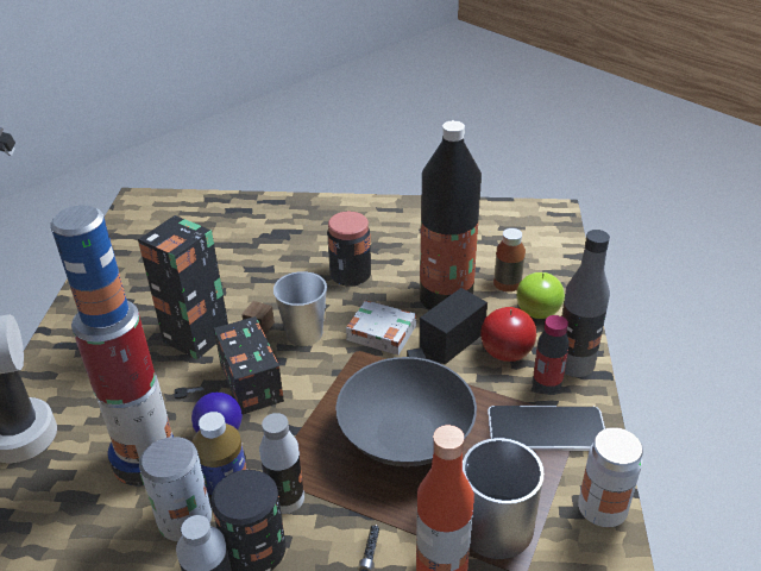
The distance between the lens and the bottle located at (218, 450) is 0.978 m.
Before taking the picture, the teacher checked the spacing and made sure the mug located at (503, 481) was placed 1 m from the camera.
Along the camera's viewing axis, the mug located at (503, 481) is 1 m out.
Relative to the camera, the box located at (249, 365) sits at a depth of 1.112 m.
